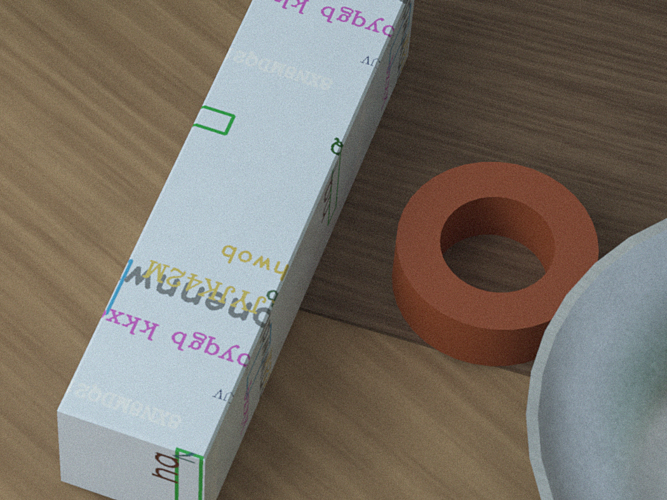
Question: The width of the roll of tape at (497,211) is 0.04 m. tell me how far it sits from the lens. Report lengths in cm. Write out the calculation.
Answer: Actual span = 4.0 cm (given)
Endpoints: (405, 207), (559, 305)
Span in the image = sqrt((559 - 405)^2 + (305 - 207)^2) = 183 px
Focal length: about 2920 px
Depth = focal length * actual span / span in the image = 2920 * 4.0 / 183 = 63.8 cm
